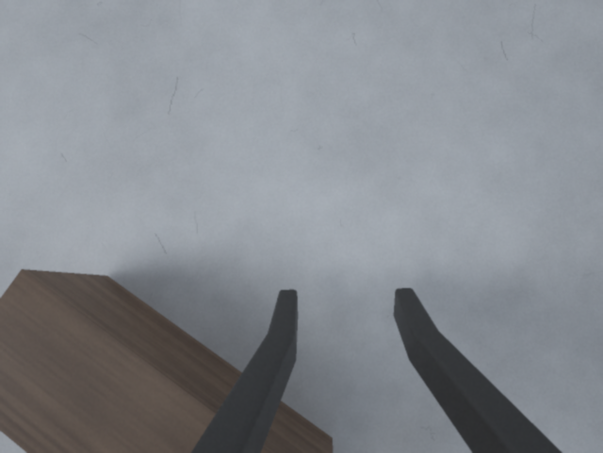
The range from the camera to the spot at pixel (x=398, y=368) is 17 centimeters.
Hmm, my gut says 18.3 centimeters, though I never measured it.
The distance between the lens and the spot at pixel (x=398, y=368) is 17 centimeters.
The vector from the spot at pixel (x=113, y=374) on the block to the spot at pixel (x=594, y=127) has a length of 21.3 centimeters.
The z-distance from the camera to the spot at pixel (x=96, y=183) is 19.1 centimeters.
